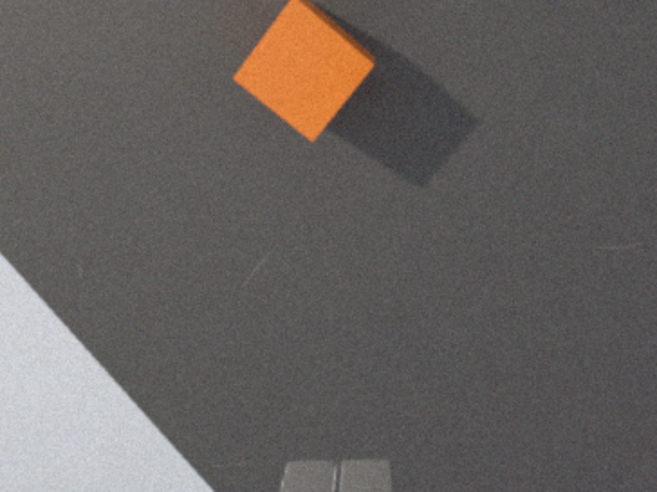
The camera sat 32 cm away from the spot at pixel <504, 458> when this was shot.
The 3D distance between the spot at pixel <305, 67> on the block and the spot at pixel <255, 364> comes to 14 cm.
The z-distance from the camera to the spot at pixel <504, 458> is 32 cm.
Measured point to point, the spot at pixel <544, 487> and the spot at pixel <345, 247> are 16 cm apart.
